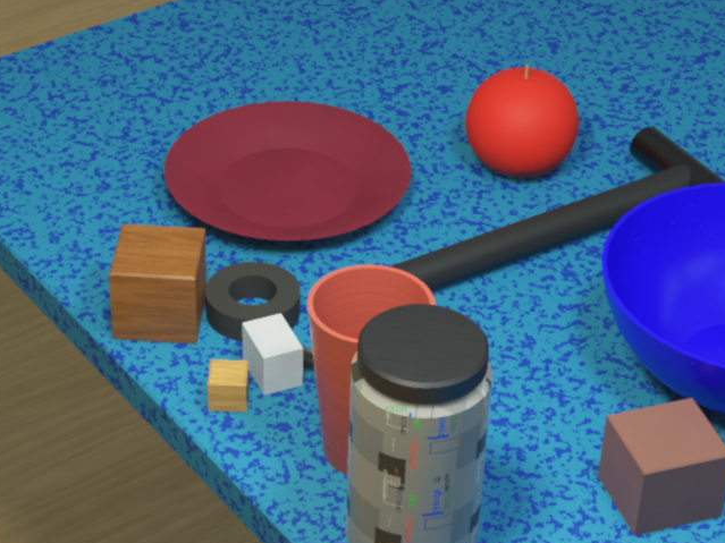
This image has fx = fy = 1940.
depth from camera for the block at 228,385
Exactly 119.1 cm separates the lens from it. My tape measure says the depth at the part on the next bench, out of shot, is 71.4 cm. 119.1 cm.
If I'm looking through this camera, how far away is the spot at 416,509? 105.4 cm.
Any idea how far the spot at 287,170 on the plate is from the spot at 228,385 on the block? 26.5 cm.
